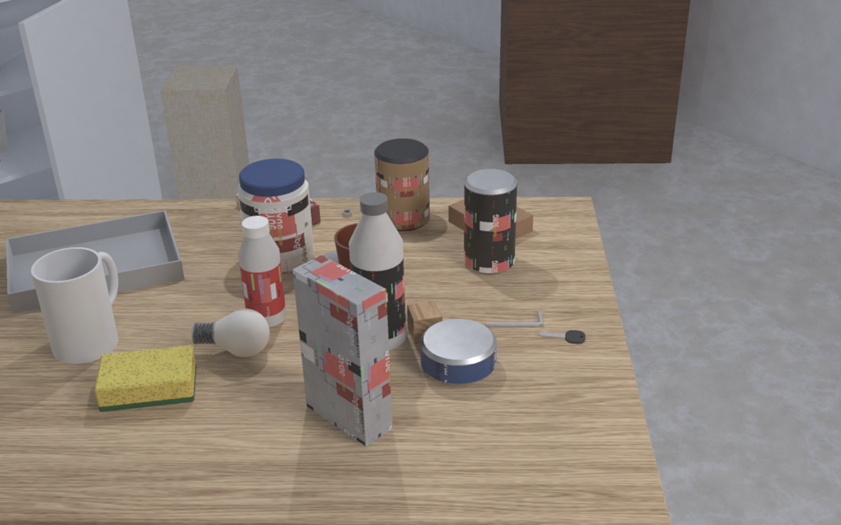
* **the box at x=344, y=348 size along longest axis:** 18 cm.
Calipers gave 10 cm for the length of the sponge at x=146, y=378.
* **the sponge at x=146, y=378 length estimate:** 10 cm.
